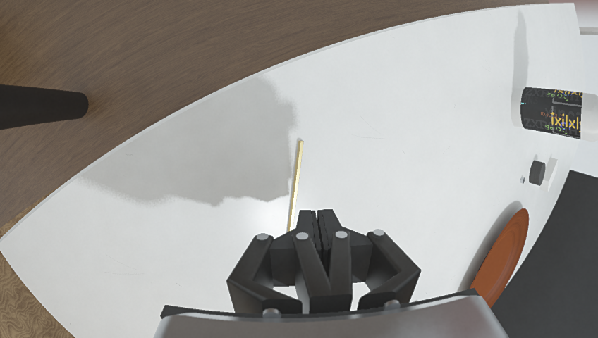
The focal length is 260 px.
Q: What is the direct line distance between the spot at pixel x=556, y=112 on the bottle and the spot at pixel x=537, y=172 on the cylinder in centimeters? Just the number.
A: 17.3
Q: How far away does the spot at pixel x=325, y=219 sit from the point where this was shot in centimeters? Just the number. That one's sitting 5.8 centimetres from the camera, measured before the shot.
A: 5.8
